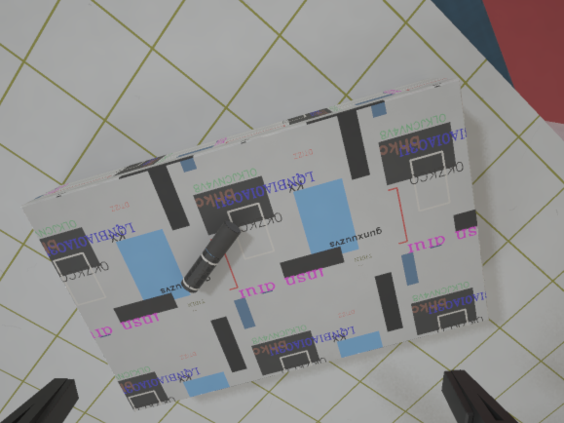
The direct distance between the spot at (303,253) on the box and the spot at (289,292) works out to 2.6 cm.
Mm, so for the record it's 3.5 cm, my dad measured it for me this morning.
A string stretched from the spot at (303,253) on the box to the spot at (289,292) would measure 3.5 cm.
